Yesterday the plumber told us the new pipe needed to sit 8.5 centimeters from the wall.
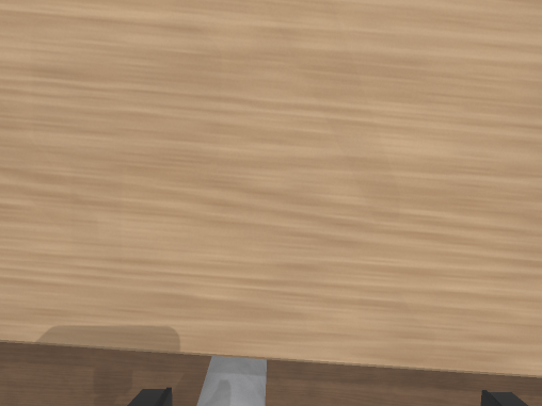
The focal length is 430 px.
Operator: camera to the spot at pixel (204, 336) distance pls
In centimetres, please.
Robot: Around 16.9 centimeters.
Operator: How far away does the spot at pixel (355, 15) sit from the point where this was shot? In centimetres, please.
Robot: Looks like 15.3 centimeters.
